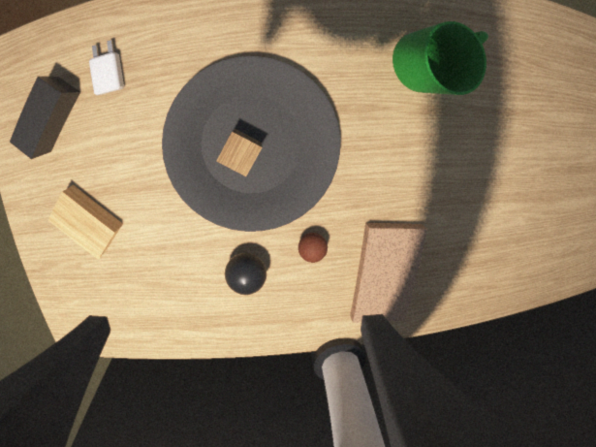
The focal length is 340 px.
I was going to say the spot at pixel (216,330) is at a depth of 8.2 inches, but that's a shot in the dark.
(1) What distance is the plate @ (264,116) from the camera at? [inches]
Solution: 15.9 inches
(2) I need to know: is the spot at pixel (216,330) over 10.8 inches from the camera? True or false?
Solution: true
